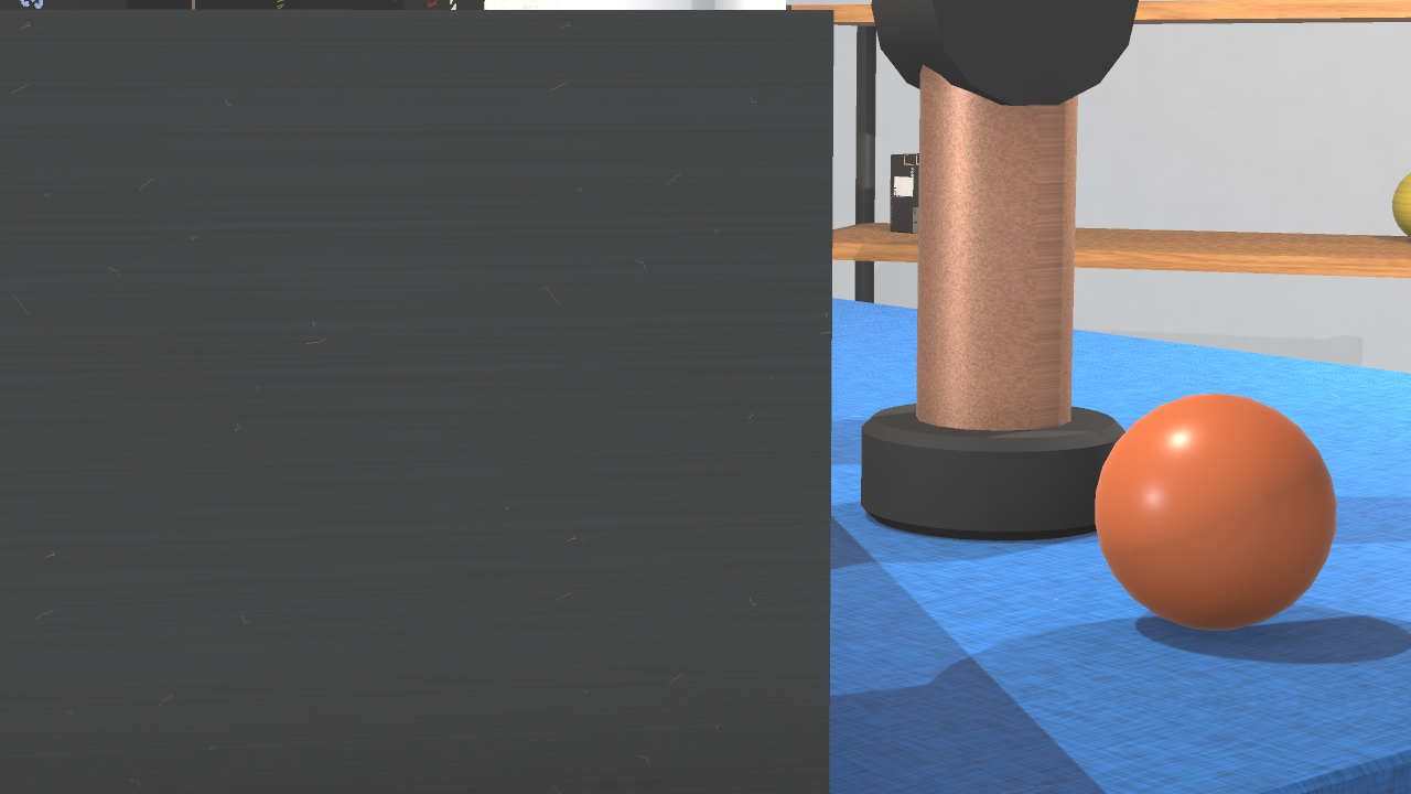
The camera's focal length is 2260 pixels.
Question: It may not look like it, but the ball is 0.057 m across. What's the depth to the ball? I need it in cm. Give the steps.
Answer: Actual size ≈ 5.7 cm (from the question)
Edge pixels: (1095, 512), (1335, 512)
Apparent size = 1335 − 1095 = 240 px
Depth = focal length × actual size ÷ apparent size = 2260 × 5.7 ÷ 240 = 53.7 cm
